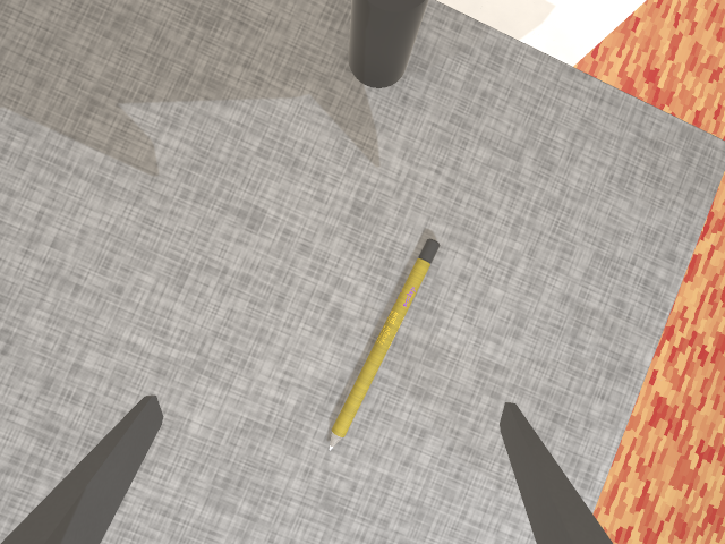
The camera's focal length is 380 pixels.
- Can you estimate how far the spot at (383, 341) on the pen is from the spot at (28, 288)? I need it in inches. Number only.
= 8
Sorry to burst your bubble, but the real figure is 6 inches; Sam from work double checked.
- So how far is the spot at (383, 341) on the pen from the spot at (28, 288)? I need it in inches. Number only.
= 6
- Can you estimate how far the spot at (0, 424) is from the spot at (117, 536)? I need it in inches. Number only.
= 3
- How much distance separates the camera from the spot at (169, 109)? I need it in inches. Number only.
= 7
